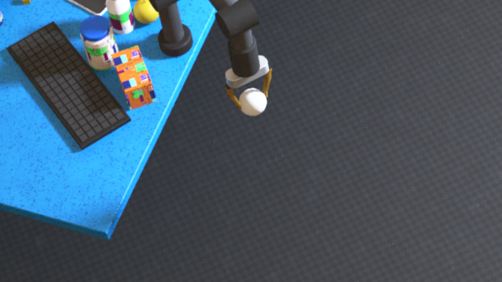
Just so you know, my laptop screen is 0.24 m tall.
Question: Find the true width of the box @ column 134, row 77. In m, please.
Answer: 0.07 m

